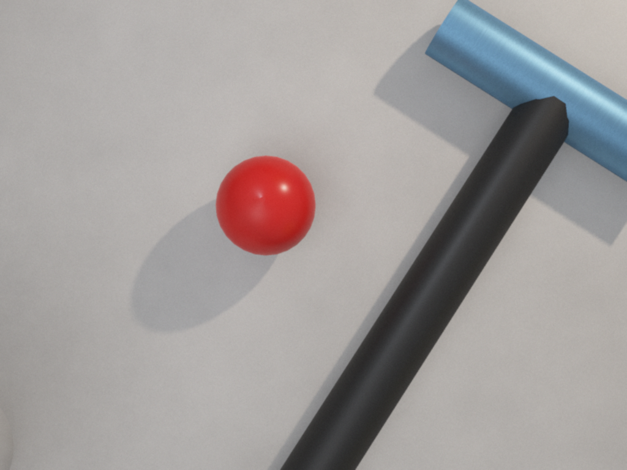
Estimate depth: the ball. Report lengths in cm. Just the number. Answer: 27.5
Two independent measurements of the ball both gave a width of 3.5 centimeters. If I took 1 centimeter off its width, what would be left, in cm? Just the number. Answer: 2.5
